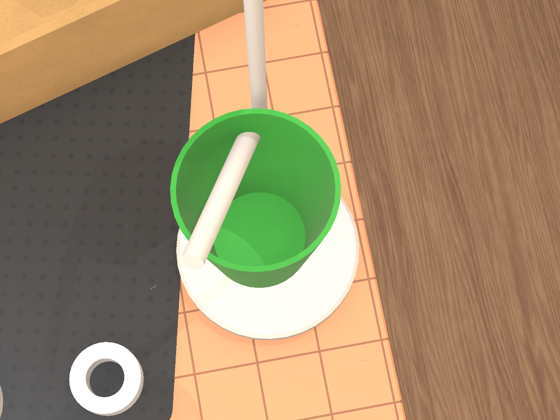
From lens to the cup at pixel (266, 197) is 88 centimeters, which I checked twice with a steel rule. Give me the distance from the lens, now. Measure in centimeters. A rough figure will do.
88 centimeters
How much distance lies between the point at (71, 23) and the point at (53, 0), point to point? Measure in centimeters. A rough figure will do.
19 centimeters
